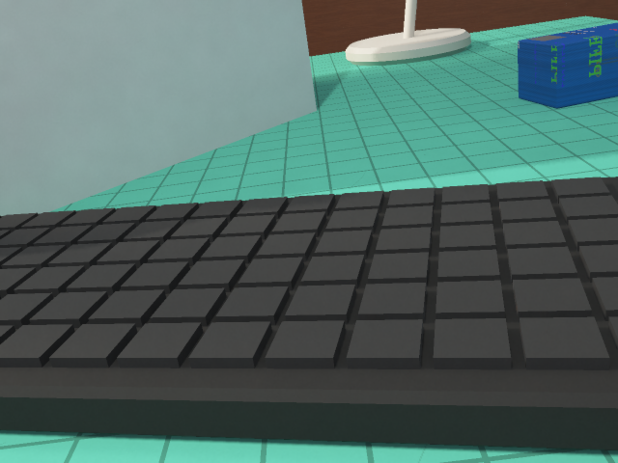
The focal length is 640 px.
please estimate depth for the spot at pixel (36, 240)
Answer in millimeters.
The camera depth at the spot at pixel (36, 240) is 248 mm.
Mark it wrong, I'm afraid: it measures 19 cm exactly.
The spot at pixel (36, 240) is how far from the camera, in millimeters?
Relative to the camera, the spot at pixel (36, 240) sits at a depth of 190 mm.
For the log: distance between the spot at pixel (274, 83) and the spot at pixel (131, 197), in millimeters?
The segment joining the spot at pixel (274, 83) and the spot at pixel (131, 197) has a length of 118 mm.
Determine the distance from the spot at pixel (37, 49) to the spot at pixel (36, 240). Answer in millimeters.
The distance from the spot at pixel (37, 49) to the spot at pixel (36, 240) is 94 mm.
